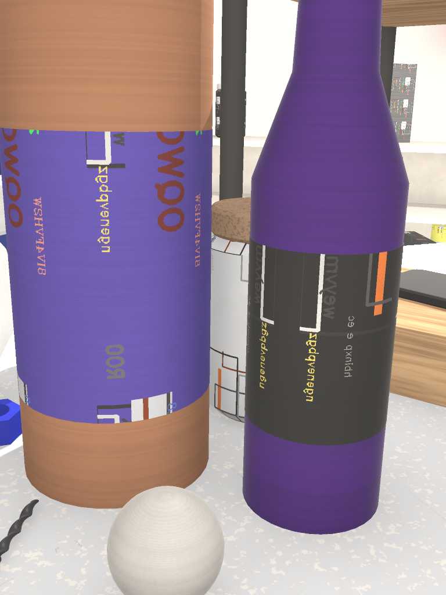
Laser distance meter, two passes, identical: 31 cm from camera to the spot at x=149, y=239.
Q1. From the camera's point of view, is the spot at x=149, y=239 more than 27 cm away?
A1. Yes

